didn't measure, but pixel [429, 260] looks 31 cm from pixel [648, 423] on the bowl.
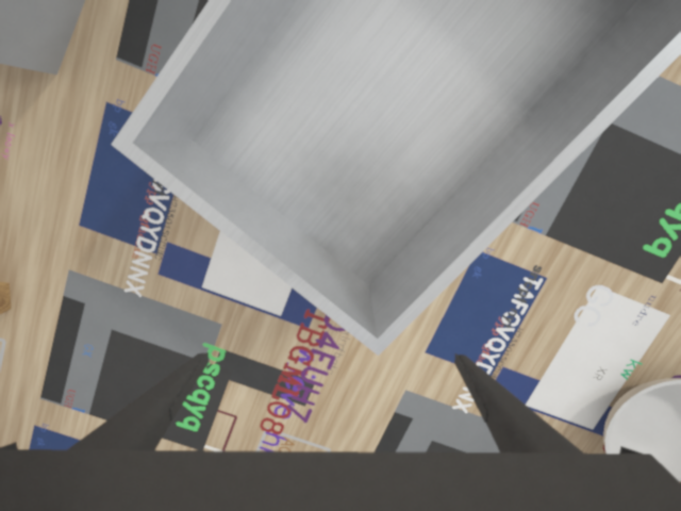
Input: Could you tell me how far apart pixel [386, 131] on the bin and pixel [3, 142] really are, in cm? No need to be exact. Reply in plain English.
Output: approx 25 cm
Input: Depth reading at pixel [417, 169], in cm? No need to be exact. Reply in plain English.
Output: About 27 cm.
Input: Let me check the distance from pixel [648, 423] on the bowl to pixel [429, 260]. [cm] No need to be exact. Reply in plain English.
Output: Roughly 24 cm in a straight line.
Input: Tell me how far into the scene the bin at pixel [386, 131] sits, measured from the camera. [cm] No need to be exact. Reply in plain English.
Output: Approximately 26 cm.
